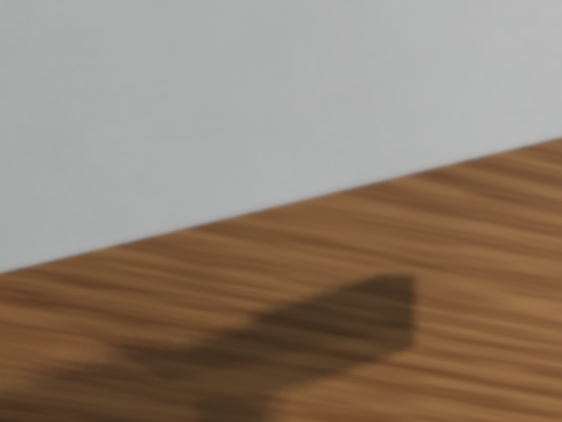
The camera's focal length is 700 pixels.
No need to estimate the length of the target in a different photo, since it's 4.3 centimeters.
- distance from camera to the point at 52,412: 14.6 centimeters
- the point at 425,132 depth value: 9.4 centimeters
